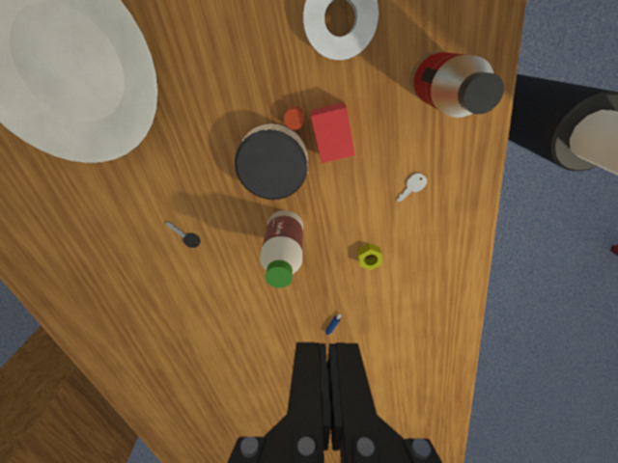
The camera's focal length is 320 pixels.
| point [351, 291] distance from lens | 51.3 cm |
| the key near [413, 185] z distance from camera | 41.5 cm |
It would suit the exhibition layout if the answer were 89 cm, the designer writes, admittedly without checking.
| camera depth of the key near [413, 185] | 41.5 cm |
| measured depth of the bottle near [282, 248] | 36.7 cm |
